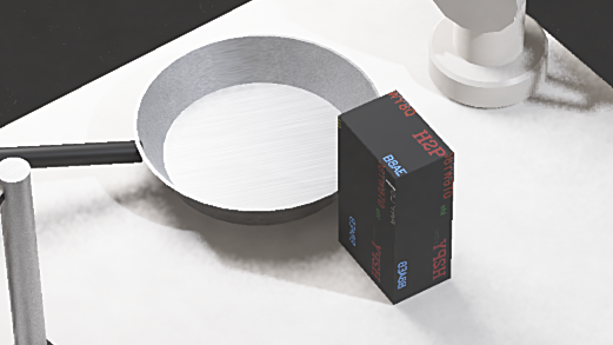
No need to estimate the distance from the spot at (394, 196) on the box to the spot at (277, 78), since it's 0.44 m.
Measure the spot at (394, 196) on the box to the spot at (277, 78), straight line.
0.44 m
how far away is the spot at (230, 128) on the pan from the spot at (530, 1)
1.85 m
